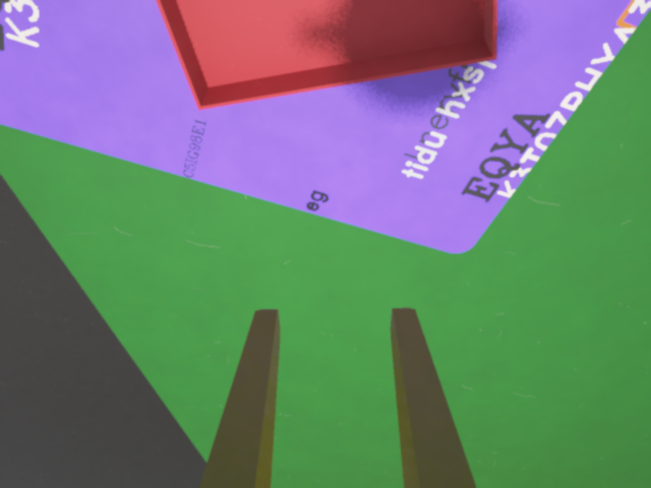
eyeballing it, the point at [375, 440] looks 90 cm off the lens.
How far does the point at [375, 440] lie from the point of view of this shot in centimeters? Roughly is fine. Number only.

77

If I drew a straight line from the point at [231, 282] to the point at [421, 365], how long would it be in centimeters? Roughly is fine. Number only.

46

